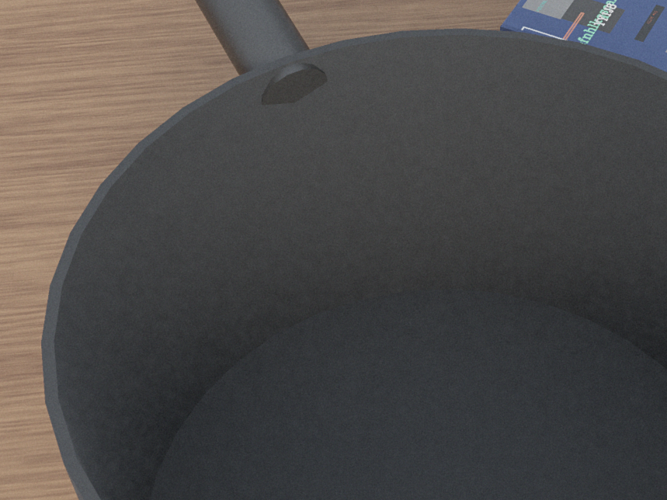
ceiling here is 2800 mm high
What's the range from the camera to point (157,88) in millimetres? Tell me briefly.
Point (157,88) sits about 535 mm away.

